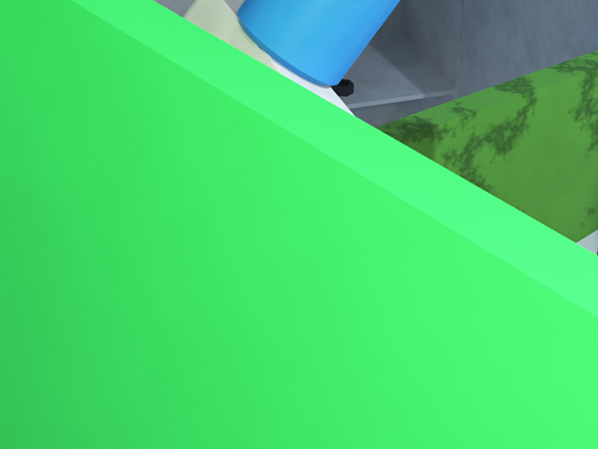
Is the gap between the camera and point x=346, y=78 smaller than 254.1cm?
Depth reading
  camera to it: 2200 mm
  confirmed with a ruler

Yes

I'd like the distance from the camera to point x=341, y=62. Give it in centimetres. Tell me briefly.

The range from the camera to point x=341, y=62 is 67.3cm.

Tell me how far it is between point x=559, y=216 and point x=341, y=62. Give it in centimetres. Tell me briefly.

From point x=559, y=216 to point x=341, y=62 it is 41.9cm.

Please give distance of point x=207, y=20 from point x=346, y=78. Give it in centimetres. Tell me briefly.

Measured point to point, point x=207, y=20 and point x=346, y=78 are 150.8cm apart.

